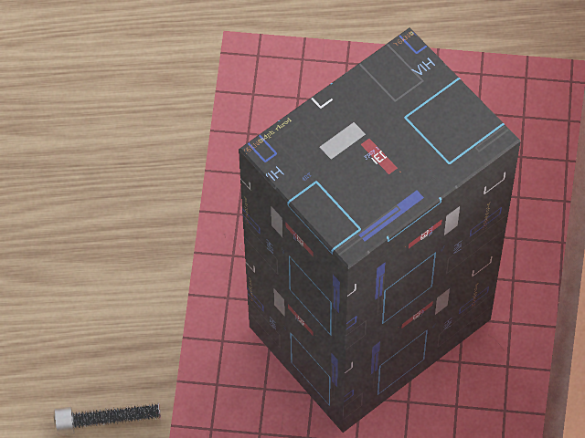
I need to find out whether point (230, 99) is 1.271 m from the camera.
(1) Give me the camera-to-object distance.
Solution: about 1.116 m
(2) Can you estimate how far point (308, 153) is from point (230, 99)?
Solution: about 0.215 m
